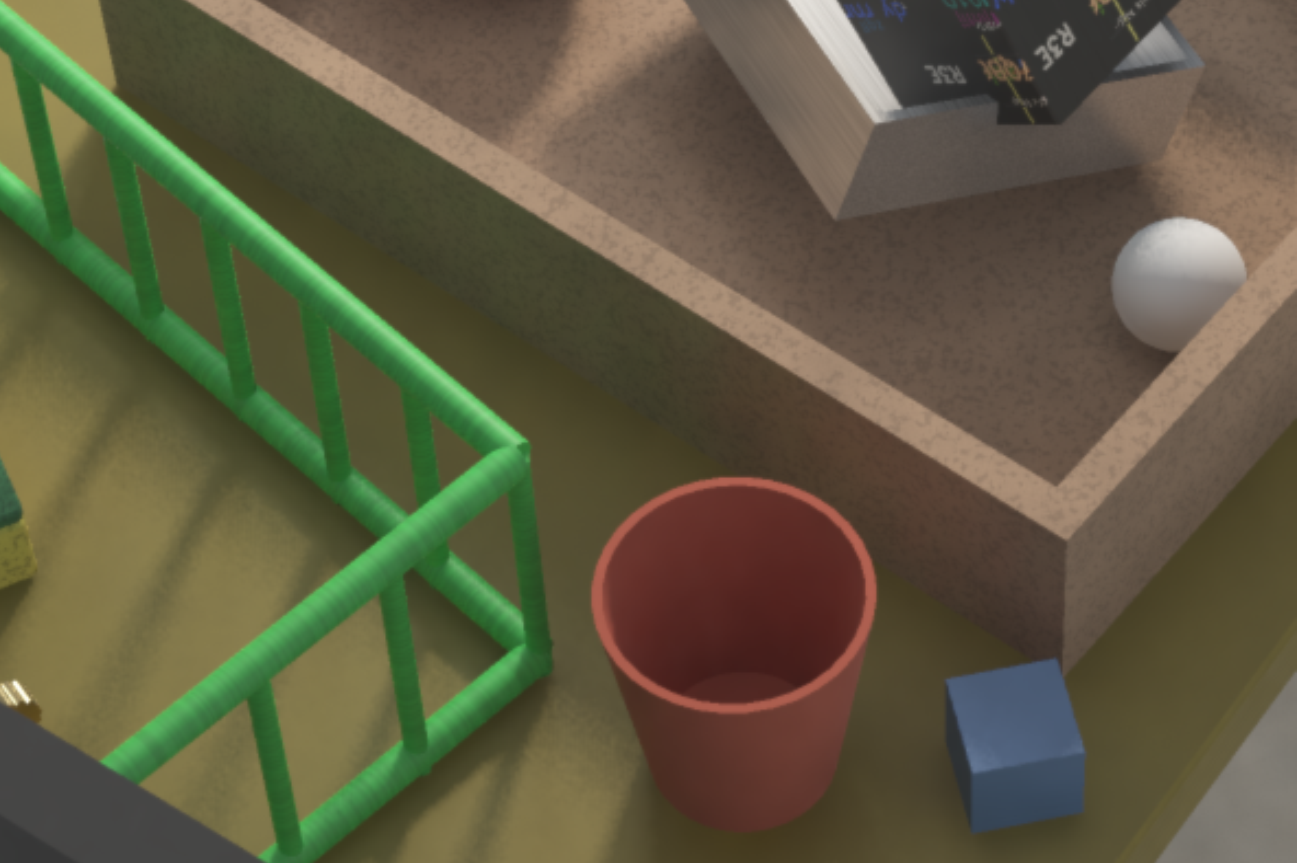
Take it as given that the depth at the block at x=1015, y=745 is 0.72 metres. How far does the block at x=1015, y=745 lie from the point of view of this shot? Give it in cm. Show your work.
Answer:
Distance from the camera = 72.0 cm (given)
Answer: 72.0 cm
